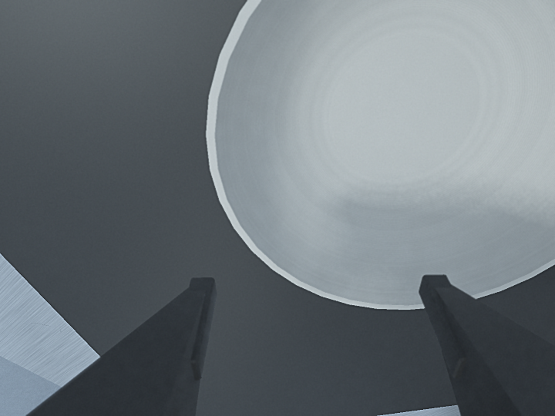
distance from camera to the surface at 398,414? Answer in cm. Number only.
31.5

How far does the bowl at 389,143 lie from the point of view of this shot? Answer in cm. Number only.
17.7

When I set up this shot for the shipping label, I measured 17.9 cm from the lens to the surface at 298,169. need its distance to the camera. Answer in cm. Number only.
17.9

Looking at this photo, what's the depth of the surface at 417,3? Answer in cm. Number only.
14.3

